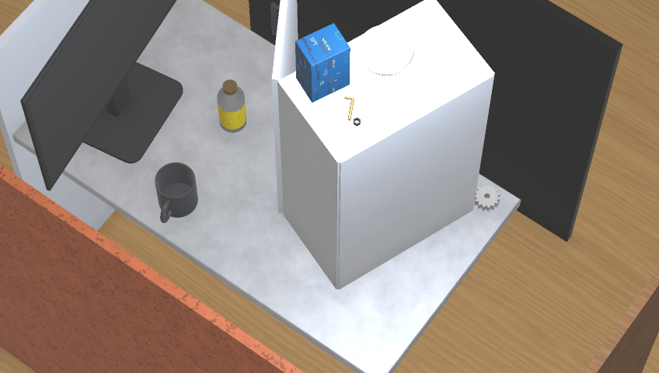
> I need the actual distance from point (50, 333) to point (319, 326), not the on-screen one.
~69 centimeters
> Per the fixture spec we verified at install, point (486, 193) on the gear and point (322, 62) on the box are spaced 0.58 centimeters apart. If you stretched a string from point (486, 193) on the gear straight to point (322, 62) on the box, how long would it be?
That 0.58 centimeters doesn't fit this picture. I'd estimate 74 centimeters.
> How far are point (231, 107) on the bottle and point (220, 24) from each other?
~29 centimeters
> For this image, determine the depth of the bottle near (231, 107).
~379 centimeters
